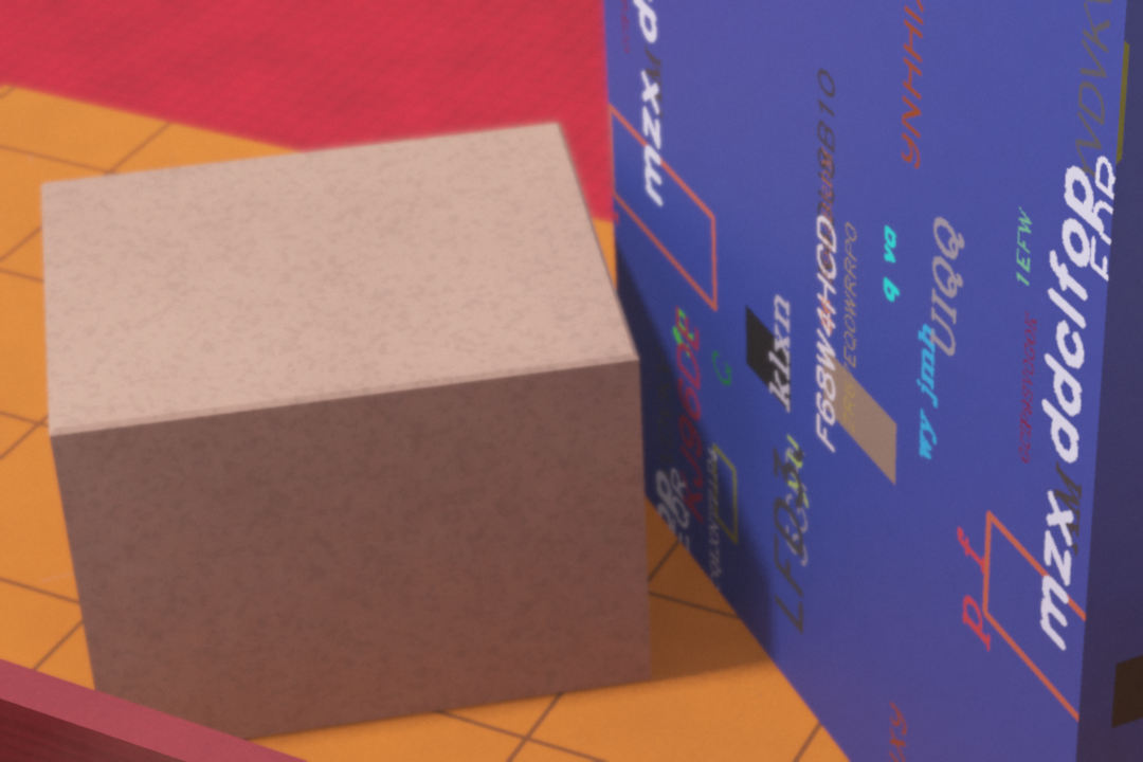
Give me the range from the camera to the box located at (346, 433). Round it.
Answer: Approx. 0.47 m
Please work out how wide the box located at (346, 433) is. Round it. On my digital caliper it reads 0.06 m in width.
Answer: 0.06 m
